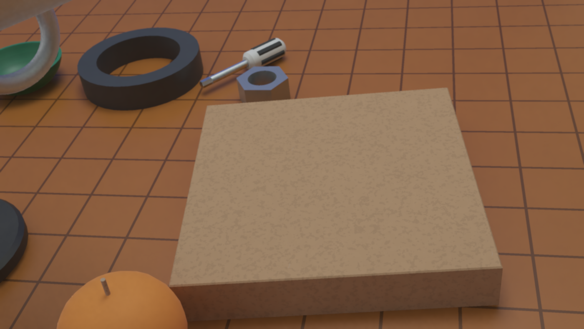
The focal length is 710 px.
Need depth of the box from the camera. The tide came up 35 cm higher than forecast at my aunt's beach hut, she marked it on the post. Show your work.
True size ≈ 18.3 cm
Opposite edges: (184, 211), (480, 195)
Apparent size = √((480 - 184)² + (211 - 195)²) = 296 px
Depth = focal length · true size / apparent size = 710 · 18.3 / 296 = 43.9 cm
